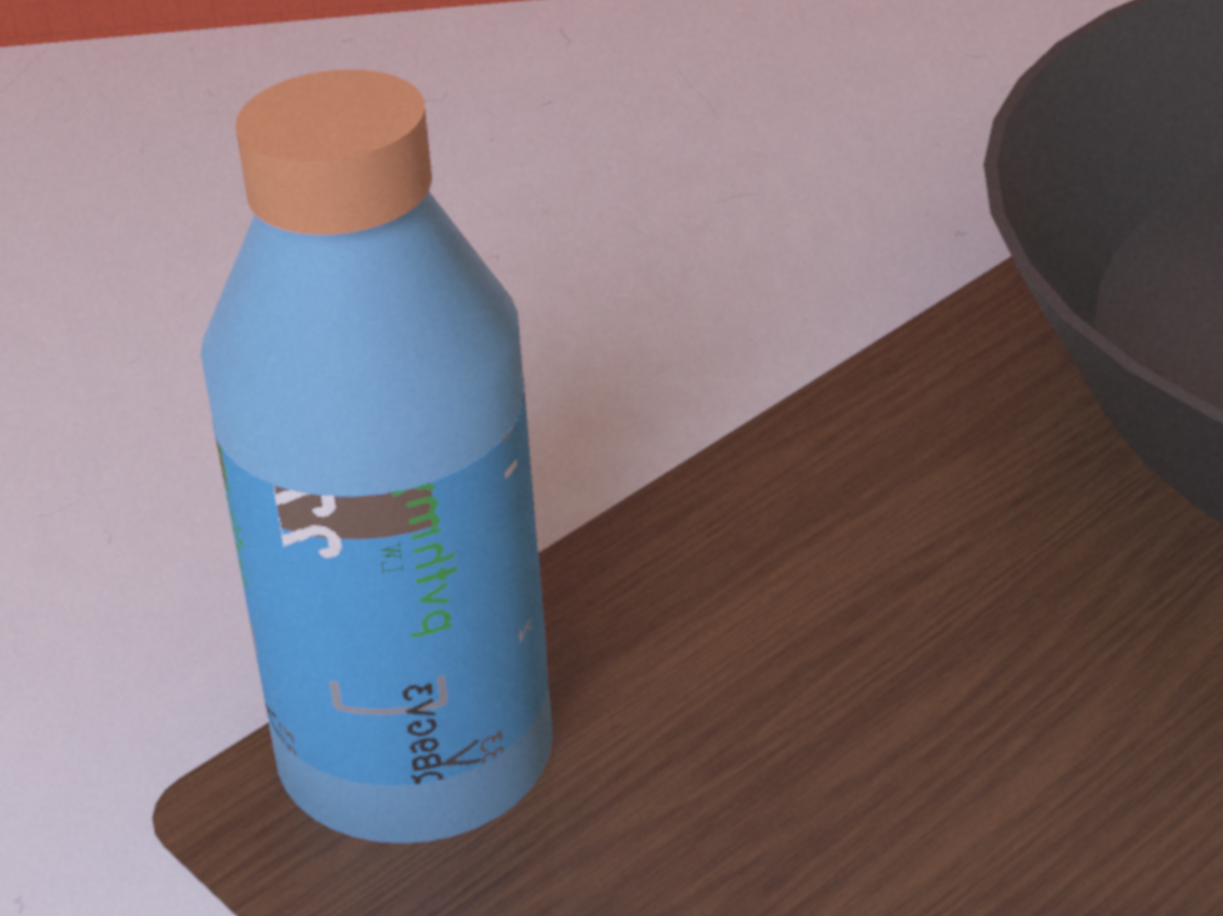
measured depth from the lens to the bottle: 13.8 in
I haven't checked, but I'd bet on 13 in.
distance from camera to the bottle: 13.8 in
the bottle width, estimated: 2 in
